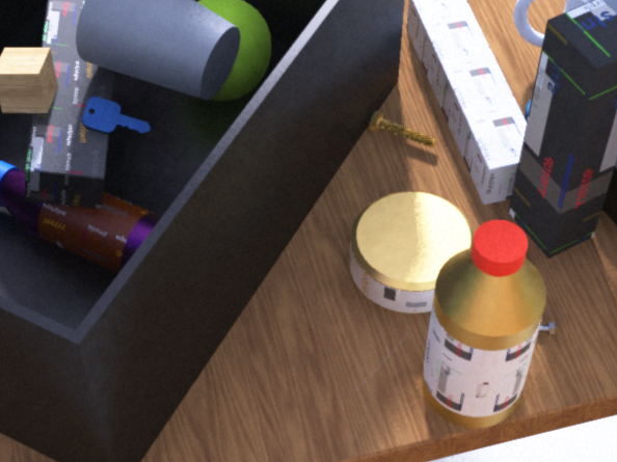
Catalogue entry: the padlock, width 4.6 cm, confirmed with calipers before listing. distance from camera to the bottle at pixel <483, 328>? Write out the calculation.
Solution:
Physical size ≈ 6.3 cm
Edges: (431, 310), (536, 336)
Apparent size = √((536 − 431)² + (336 − 310)²) = 108 px
Focal length ≈ 1260 px
Distance = focal length × physical size ÷ apparent size = 1260 × 6.3 ÷ 108 = 73.5 cm
